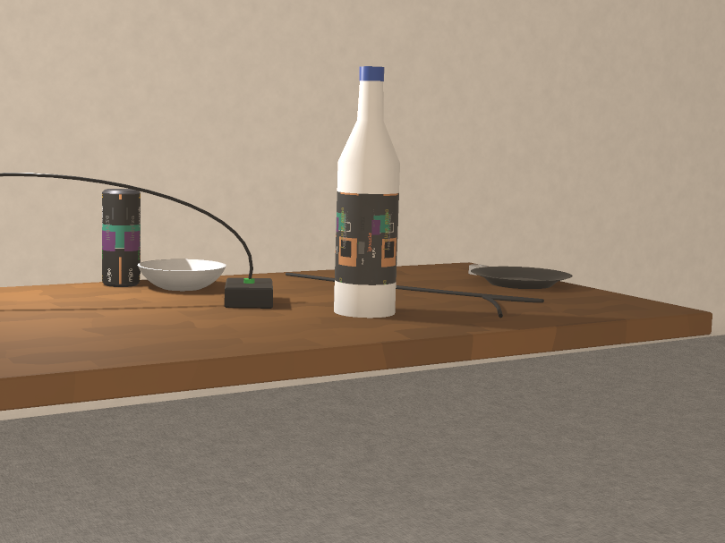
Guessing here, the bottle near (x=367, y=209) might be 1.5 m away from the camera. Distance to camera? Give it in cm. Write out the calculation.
Physical span ≈ 30.1 cm
Endpoints: (364, 317), (371, 67)
Span in the image = √((371 - 364)² + (317 - 67)²) = 250 px
Focal length ≈ 1060 px
Distance = focal length · physical span / span in the image = 1060 · 30.1 / 250 = 127.6 cm
